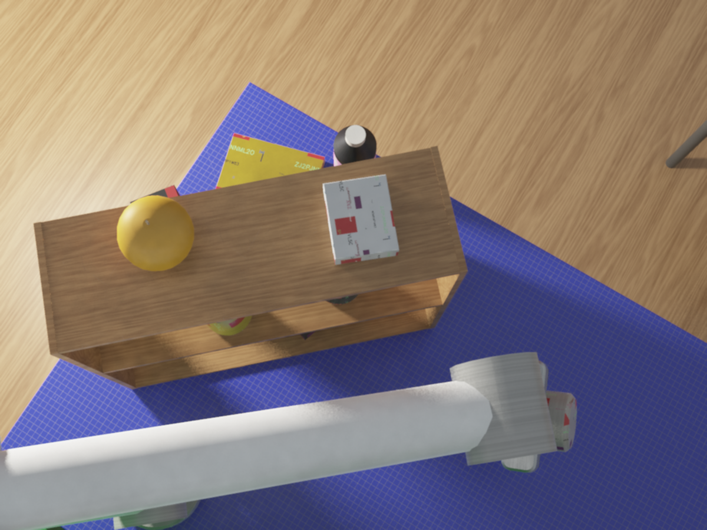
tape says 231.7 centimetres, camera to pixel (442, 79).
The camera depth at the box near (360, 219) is 101.1 centimetres.
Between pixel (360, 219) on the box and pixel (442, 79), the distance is 139.3 centimetres.
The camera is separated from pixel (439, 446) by 94.8 centimetres.
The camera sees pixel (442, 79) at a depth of 231.7 centimetres.
